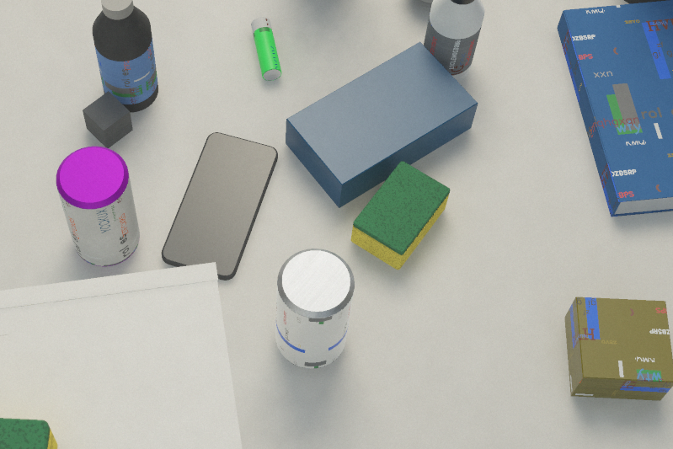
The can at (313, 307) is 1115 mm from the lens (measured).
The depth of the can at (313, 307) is 1115 mm.
